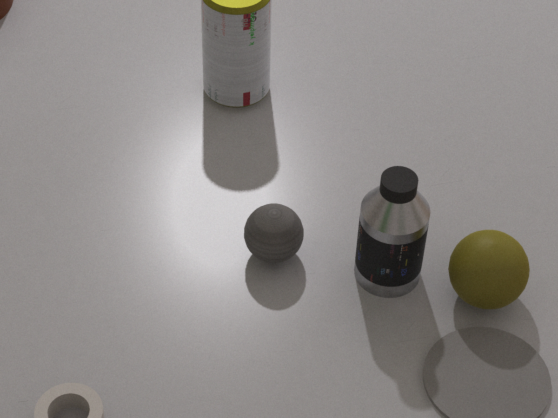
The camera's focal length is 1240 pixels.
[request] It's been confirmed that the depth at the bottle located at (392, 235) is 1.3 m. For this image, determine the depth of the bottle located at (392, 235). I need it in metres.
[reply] 1.3 m
